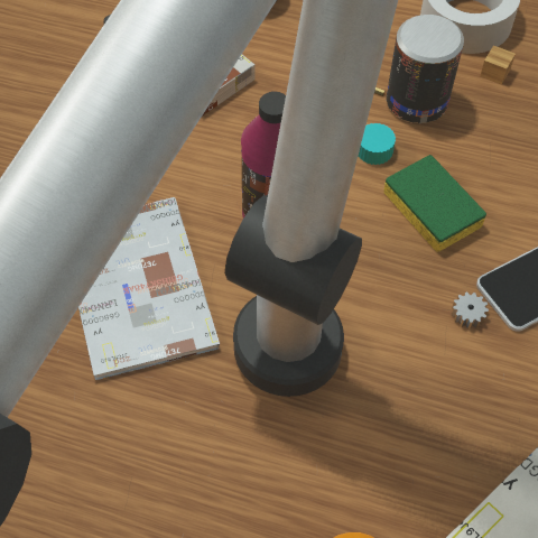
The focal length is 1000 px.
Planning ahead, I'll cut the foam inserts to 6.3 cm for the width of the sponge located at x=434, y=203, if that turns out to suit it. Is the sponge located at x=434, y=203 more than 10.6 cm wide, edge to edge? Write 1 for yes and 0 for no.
0
